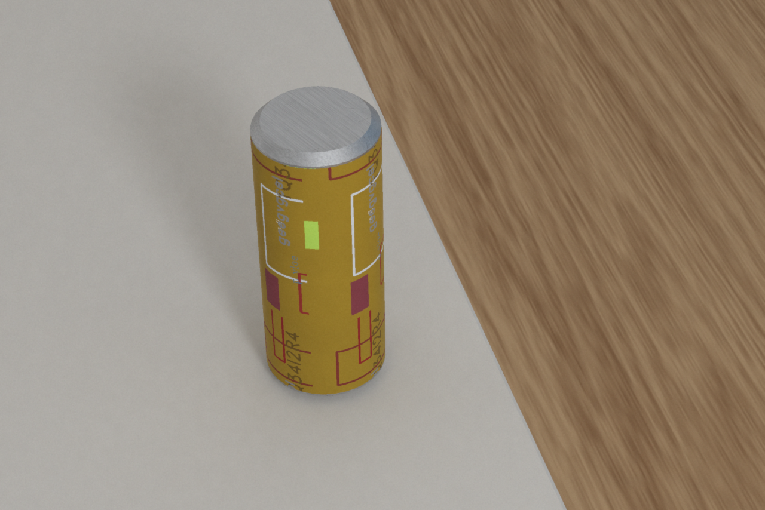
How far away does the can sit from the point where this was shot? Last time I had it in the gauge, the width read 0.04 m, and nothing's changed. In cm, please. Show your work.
Actual size ~ 4.0 cm (from the question)
Opposite edges: (258, 242), (383, 239)
Size in pixels = sqrt((383 - 258)**2 + (242 - 239)**2) = 125 px
Focal length ~ 1890 px
Depth = focal length * actual size / size in pixels = 1890 * 4.0 / 125 = 60.5 cm
